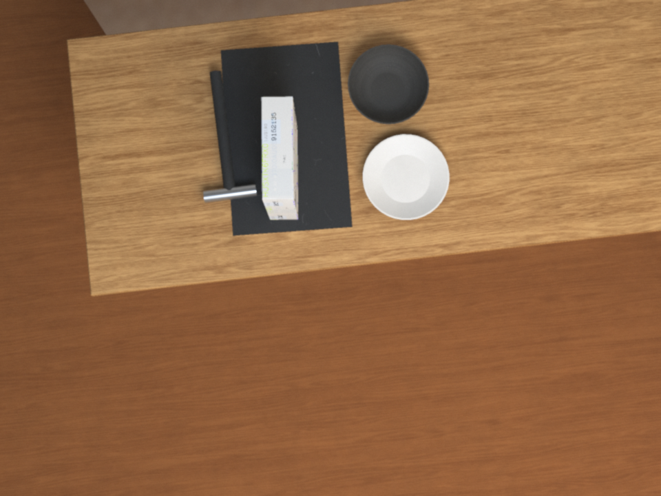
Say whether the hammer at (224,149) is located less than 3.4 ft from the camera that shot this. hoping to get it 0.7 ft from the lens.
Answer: no
